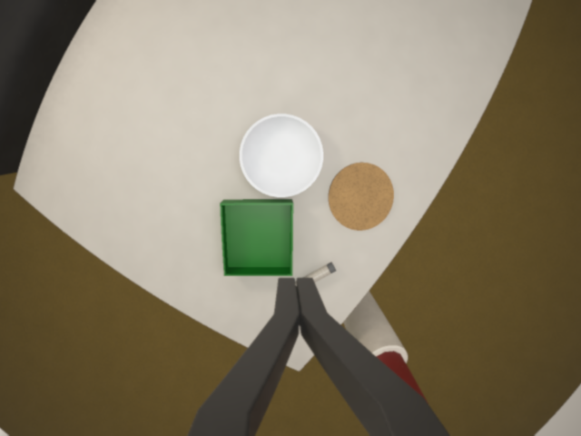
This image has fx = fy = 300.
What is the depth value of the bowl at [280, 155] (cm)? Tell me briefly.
Roughly 40.1 centimetres from the viewpoint.

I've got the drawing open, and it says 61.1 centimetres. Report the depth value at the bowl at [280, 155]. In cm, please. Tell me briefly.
The camera is 61.1 centimetres from the bowl at [280, 155].

